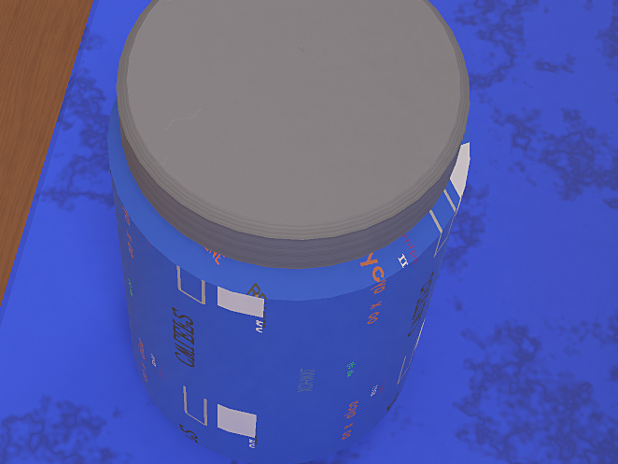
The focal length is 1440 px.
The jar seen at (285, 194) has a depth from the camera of 24.1 centimetres.
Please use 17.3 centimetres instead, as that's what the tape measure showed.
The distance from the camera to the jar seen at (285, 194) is 17.3 centimetres.
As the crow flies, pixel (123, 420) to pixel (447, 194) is 8.3 centimetres.
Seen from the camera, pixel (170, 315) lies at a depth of 20 centimetres.
